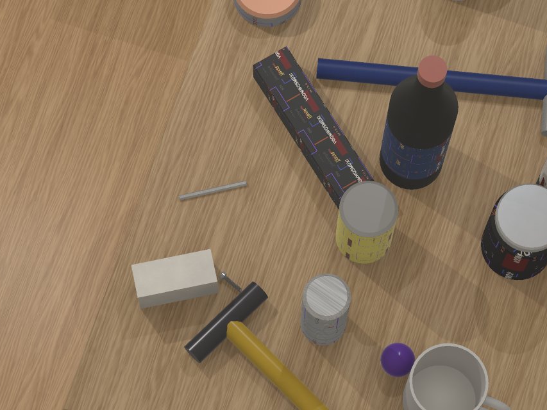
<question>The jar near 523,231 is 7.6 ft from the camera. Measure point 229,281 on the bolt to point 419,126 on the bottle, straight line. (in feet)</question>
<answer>1.1</answer>
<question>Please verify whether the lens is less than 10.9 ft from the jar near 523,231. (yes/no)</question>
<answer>yes</answer>
